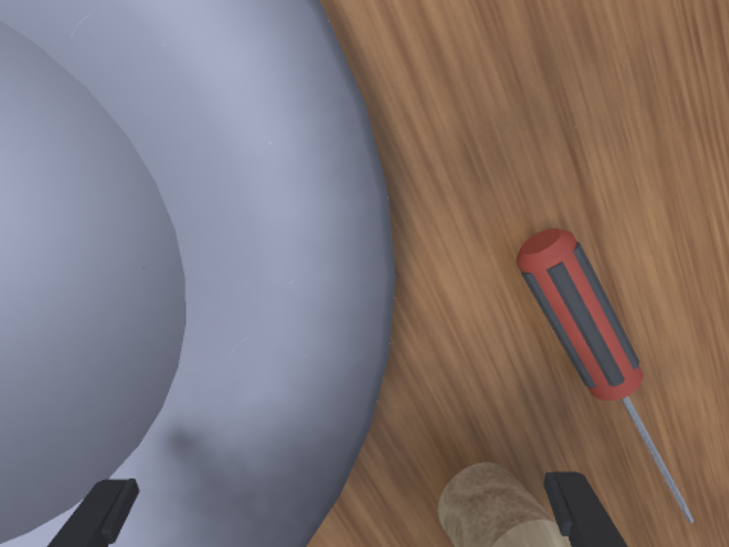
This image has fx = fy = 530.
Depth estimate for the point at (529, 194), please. I'd estimate 178 millimetres.
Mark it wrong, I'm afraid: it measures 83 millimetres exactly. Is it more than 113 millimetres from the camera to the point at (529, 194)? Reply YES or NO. NO
